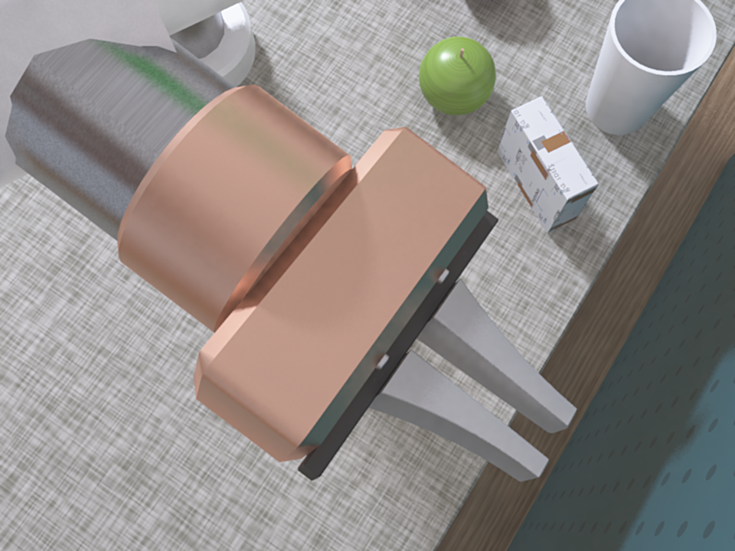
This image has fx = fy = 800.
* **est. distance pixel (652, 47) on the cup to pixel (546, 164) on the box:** 150 millimetres
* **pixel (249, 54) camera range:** 682 millimetres
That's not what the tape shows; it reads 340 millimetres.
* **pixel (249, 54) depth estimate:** 340 millimetres
